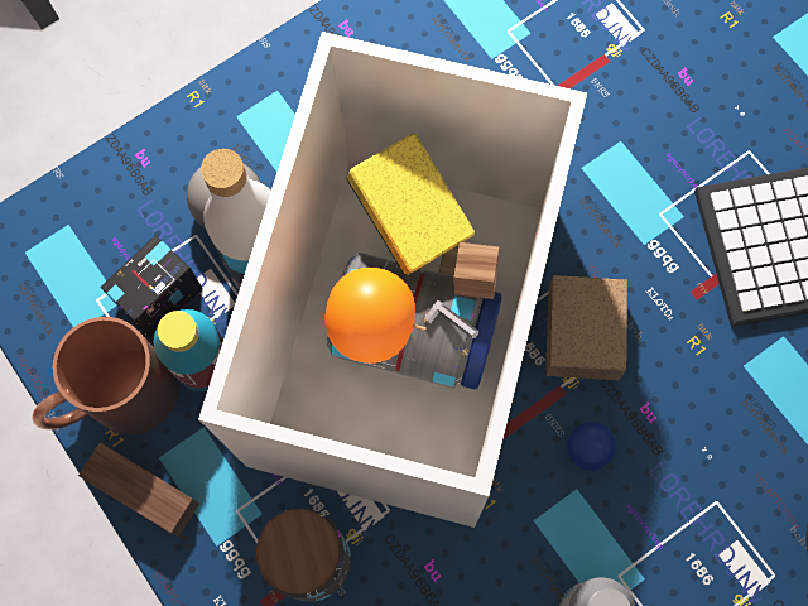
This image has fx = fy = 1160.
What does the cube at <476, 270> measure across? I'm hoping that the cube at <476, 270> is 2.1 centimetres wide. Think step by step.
Distance ~ 88.5 cm
Edges: (456, 268), (496, 273)
Apparent size = sqrt((496 - 456)**2 + (273 - 268)**2) = 40 px
Physical size = distance * apparent size / focal length = 88.5 * 40 / 1160 = 3.1 cm
